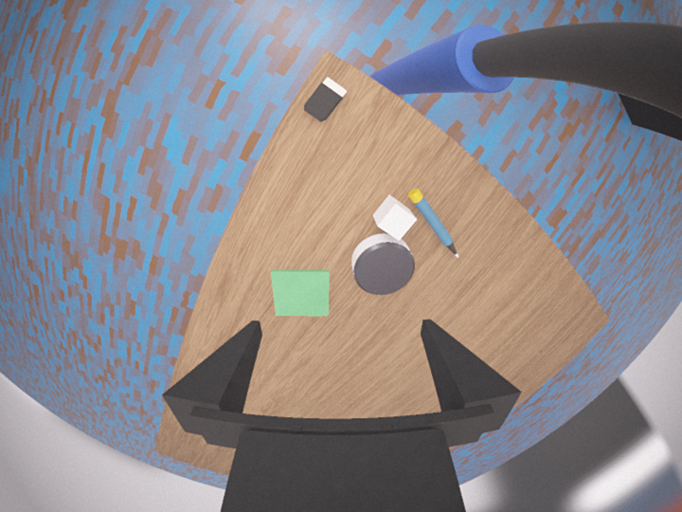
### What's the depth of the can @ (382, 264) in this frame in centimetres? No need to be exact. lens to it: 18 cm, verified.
18 cm

